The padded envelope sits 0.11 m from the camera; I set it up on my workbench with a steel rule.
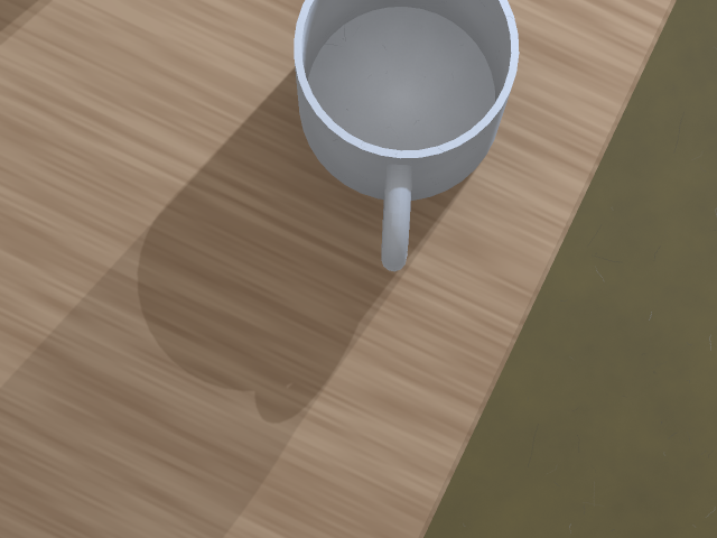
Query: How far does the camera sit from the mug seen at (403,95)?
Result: 0.935 m
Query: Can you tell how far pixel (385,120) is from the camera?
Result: 0.933 m
